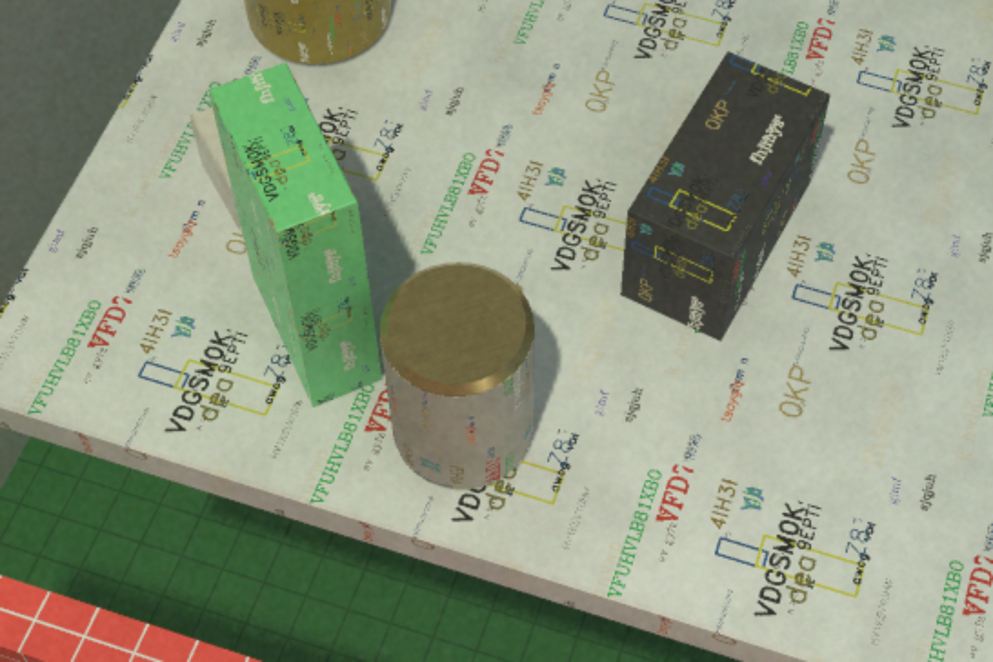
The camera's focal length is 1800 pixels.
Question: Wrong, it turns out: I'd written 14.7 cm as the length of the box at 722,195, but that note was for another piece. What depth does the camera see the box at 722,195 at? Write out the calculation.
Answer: Real size ≈ 14.5 cm
Edges: (655, 309), (786, 76)
Size in the image = √((786 - 655)² + (309 - 76)²) = 267 px
Depth = focal length · real size / size in the image = 1800 · 14.5 / 267 = 97.8 cm
